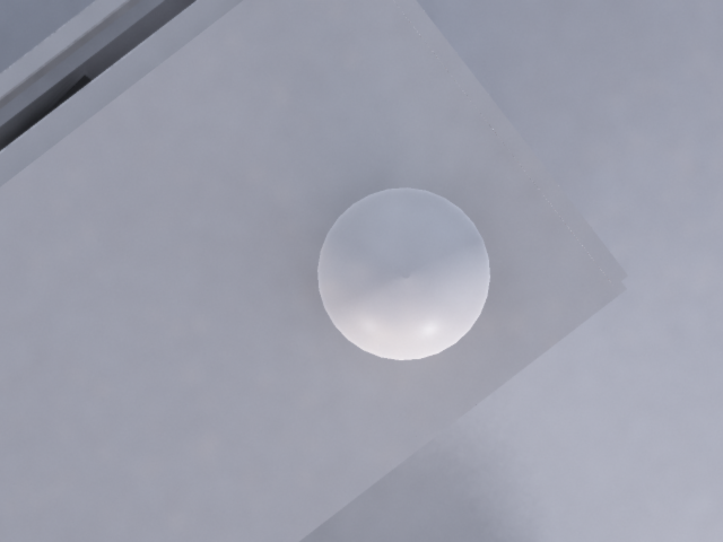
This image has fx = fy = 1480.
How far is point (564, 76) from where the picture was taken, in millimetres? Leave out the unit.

938

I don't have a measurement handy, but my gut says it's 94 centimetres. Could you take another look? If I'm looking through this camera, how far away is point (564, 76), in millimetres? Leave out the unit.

938

